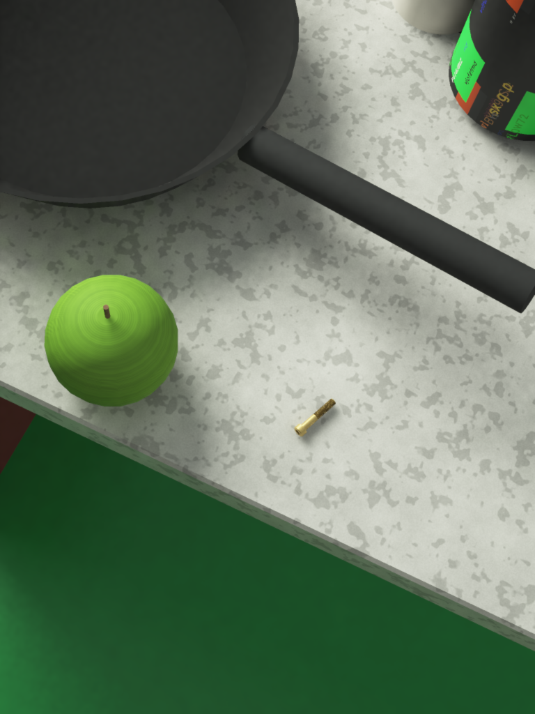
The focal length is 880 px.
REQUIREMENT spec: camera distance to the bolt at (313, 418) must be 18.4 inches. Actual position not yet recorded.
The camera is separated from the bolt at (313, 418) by 17.9 inches.
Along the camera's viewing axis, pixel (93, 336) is 15.8 inches out.
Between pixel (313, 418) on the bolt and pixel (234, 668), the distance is 34.2 inches.
